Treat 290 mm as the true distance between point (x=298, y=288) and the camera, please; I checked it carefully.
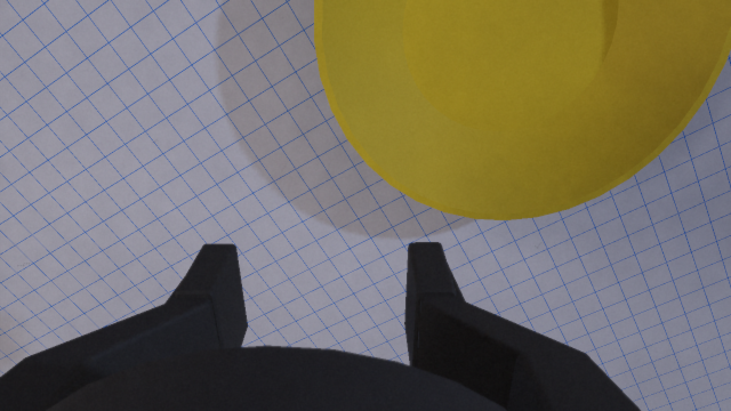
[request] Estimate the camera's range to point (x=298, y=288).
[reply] 290 mm
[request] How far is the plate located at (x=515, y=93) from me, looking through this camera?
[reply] 233 mm
